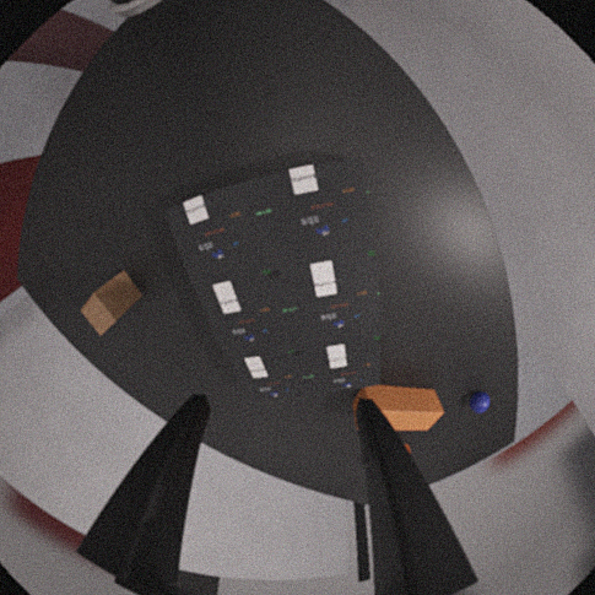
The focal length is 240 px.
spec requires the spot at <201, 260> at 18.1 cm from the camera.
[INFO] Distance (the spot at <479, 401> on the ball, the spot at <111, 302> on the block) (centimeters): 55.3
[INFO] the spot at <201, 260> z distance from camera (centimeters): 19.9
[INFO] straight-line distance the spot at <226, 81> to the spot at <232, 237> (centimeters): 15.3
